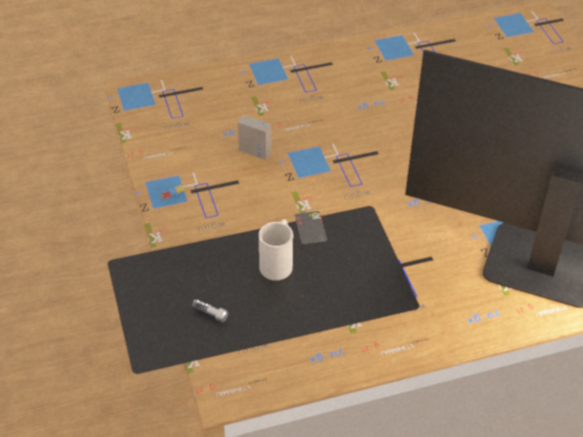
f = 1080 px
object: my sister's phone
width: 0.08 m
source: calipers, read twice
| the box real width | 0.08 m |
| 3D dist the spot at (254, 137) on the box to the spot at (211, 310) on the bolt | 0.46 m |
